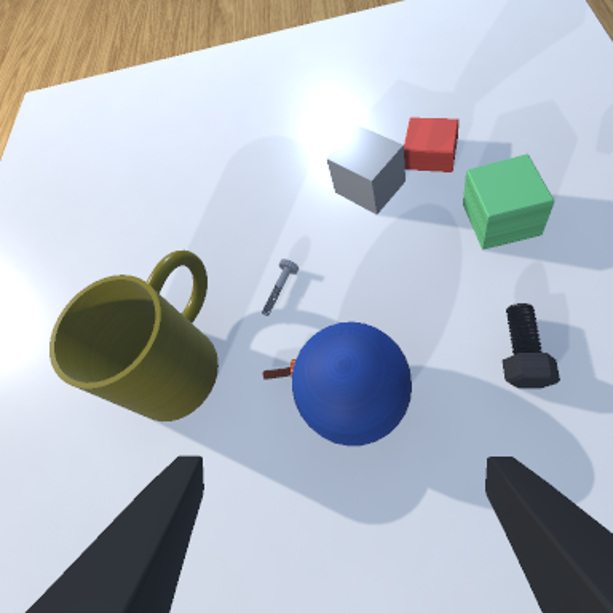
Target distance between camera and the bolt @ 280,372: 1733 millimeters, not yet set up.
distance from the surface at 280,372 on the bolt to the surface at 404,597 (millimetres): 134
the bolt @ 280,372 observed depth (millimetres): 310
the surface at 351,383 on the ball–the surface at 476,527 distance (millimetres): 104
